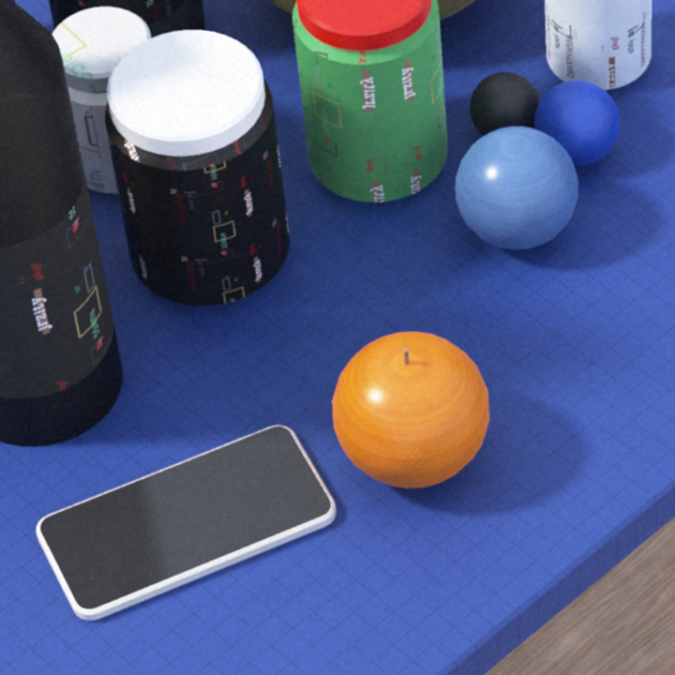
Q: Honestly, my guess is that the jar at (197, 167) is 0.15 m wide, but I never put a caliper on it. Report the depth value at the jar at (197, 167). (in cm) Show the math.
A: Physical span ≈ 8.6 cm
Edges: (116, 178), (278, 157)
Span in pixels = sqrt((278 - 116)^2 + (178 - 157)^2) = 163 px
Focal length ≈ 3160 px
Distance = focal length * physical span / span in pixels = 3160 * 8.6 / 163 = 166.7 cm
